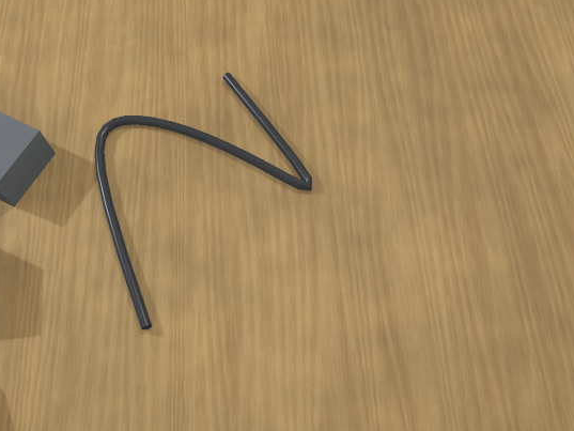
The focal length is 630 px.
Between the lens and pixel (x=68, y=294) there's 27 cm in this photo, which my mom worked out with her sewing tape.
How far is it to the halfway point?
That comes to 13.5 cm.
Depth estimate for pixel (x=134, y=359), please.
25.7 cm.
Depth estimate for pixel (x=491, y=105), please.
That's 30.6 cm.
